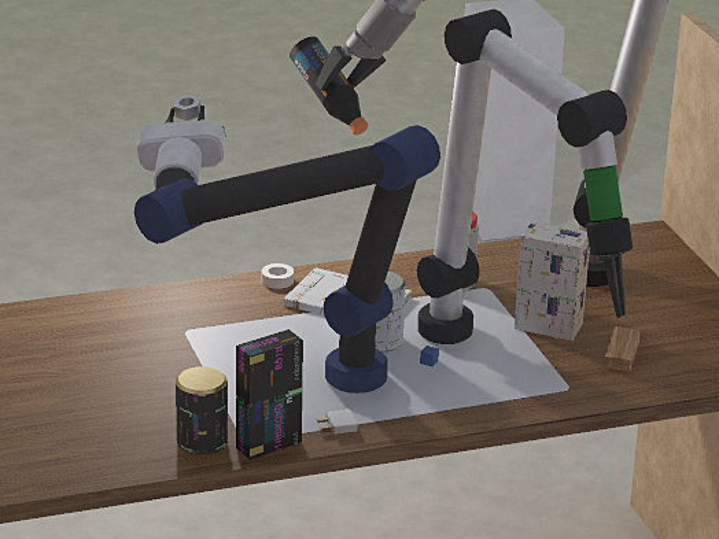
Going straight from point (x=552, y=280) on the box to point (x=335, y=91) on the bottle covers 0.5 metres.
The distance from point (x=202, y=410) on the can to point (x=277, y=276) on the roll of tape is 0.5 metres.
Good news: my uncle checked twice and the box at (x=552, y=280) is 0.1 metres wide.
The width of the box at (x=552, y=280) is 0.1 metres.
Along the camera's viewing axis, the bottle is 3.3 metres out.
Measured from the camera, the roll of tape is 3.3 metres away.
